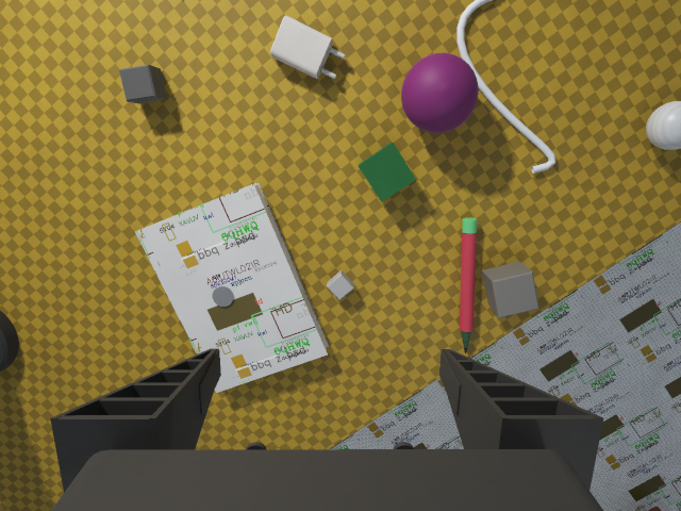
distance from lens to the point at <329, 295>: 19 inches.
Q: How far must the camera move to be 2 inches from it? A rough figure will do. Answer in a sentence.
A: Going by the figure you gave, it's 17 inches.
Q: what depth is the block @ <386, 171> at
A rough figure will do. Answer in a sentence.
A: The depth is 17 inches.
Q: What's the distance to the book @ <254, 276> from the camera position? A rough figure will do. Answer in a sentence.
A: That's 18 inches.
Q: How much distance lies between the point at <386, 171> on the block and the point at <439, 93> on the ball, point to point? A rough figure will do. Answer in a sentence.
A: I get 3 inches.
